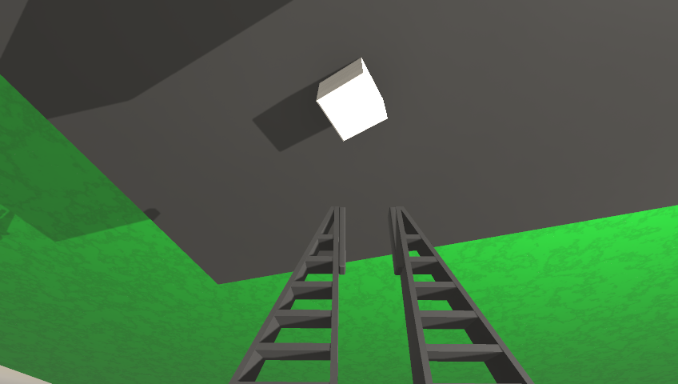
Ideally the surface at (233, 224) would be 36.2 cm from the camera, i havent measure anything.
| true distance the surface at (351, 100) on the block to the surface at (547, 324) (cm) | 287.8 |
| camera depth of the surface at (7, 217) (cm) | 159.4 |
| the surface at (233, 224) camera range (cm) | 29.3 |
